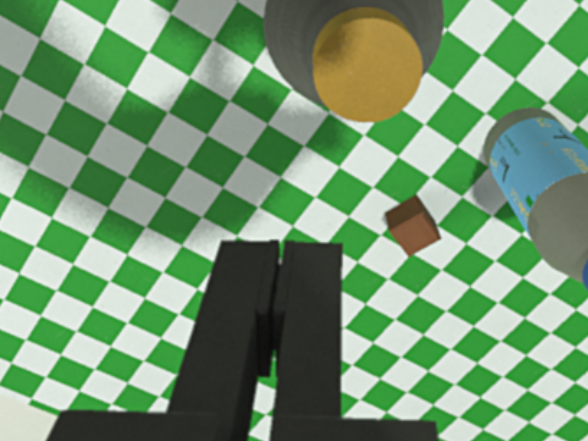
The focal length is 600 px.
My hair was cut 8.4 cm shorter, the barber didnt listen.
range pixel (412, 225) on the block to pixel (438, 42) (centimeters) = 16.3
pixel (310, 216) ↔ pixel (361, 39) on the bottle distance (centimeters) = 22.4
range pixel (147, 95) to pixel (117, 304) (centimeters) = 15.2
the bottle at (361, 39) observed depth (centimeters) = 15.6
